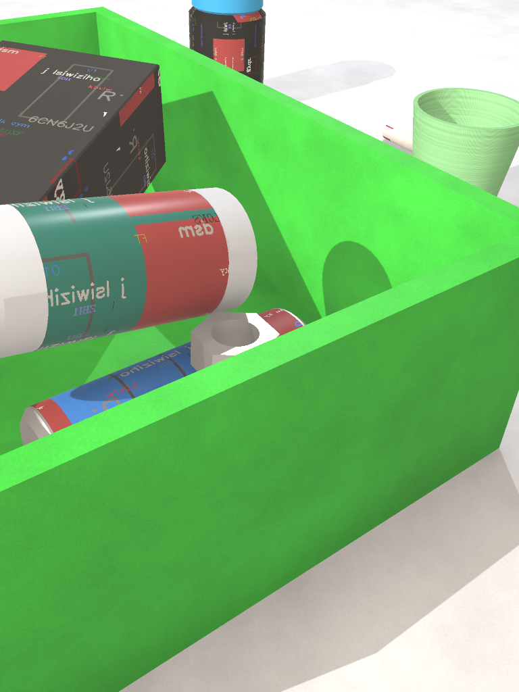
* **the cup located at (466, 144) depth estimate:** 47.6 centimetres
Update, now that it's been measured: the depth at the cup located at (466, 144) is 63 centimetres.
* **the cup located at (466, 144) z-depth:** 63 centimetres
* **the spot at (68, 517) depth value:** 25.4 centimetres
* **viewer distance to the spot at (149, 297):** 36.7 centimetres
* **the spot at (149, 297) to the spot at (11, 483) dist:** 15.5 centimetres
